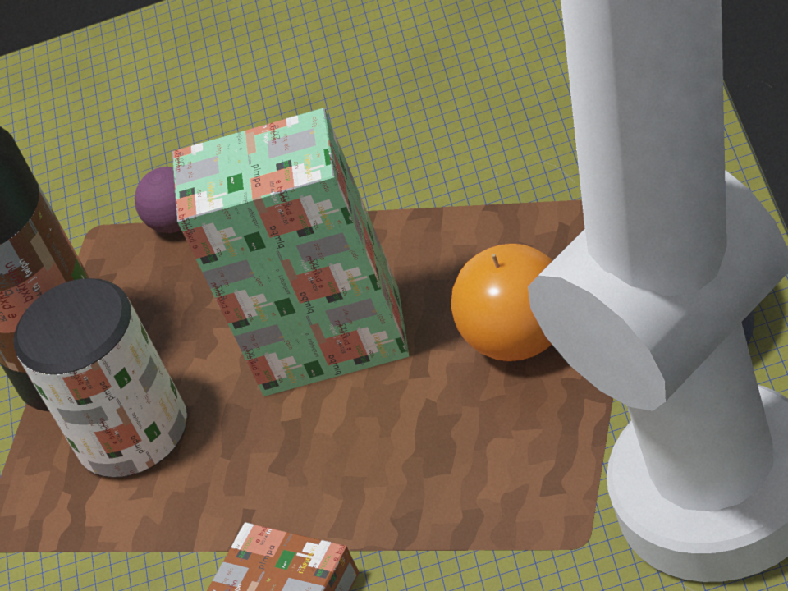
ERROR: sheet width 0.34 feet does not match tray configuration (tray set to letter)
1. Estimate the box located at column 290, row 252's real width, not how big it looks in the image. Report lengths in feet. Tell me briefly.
Around 0.4 feet, I'd say.
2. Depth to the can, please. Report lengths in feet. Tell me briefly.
Approximately 4.7 feet.
